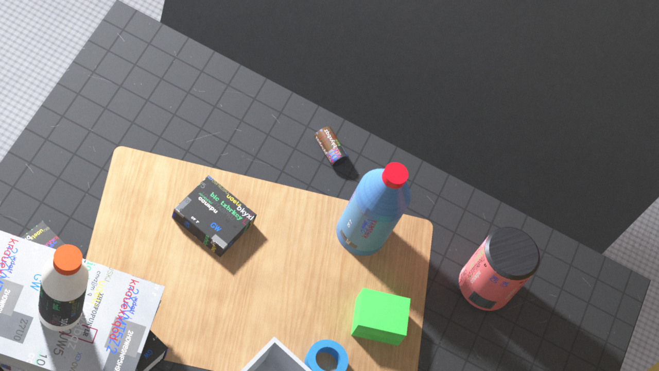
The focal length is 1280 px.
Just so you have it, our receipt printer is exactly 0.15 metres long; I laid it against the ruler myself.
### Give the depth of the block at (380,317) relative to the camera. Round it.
~1.6 metres

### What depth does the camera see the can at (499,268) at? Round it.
~1.6 metres

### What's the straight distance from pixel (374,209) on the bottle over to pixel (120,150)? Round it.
~0.3 metres

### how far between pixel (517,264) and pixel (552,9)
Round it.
~0.4 metres

